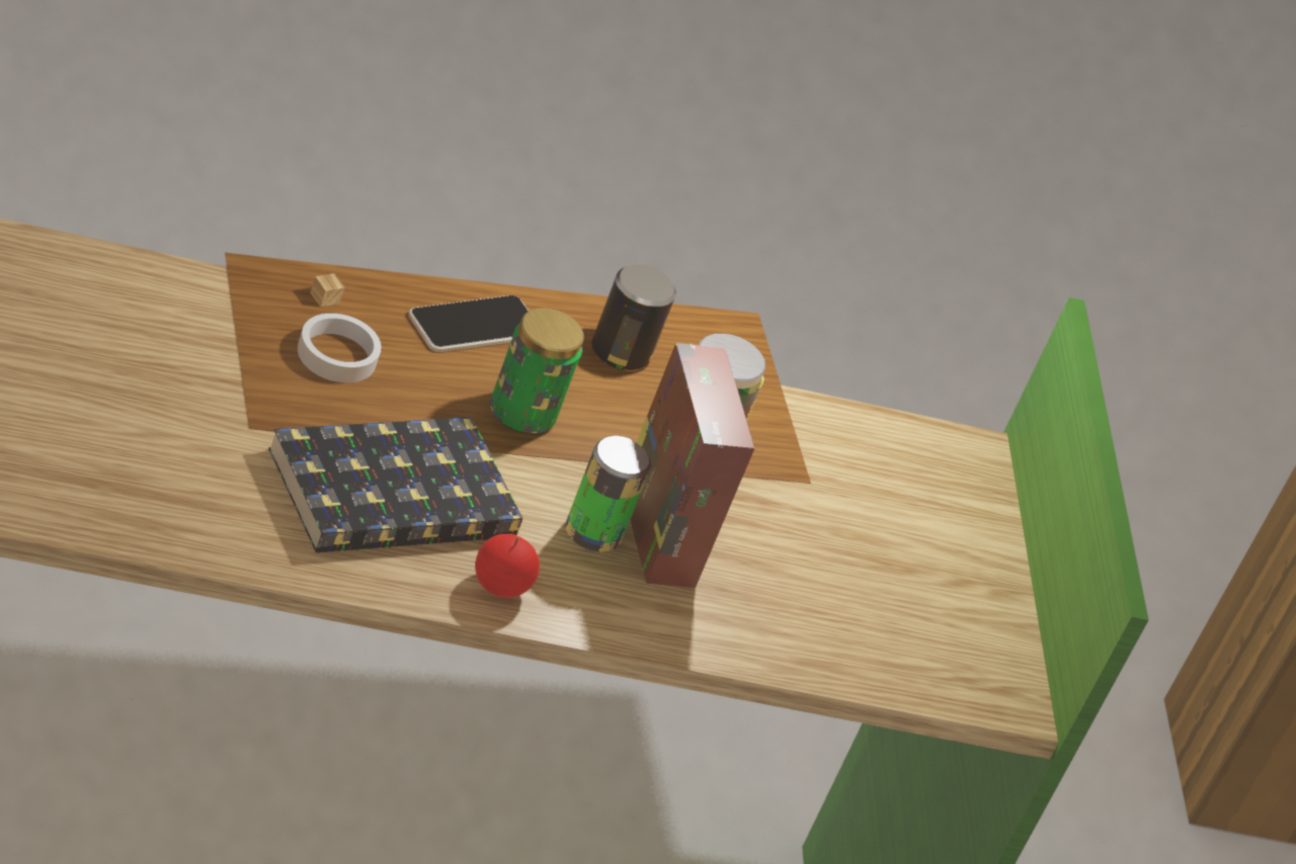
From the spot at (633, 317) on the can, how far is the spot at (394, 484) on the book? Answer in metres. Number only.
0.41

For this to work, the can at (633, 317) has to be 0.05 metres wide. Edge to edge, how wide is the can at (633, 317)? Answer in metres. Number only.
0.07

